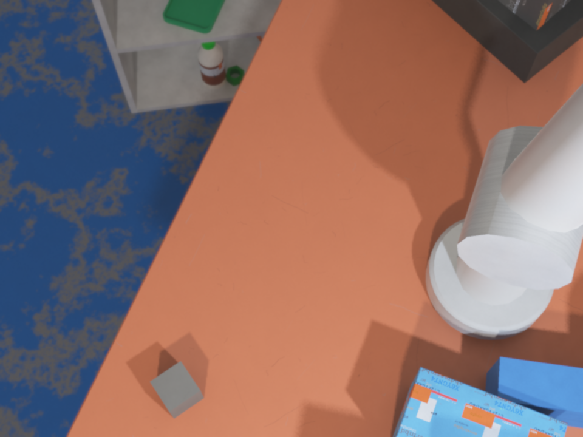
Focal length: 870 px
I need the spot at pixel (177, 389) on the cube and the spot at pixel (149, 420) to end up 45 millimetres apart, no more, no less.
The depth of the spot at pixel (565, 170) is 583 millimetres.
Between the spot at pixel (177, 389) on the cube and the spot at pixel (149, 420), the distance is 50 millimetres.
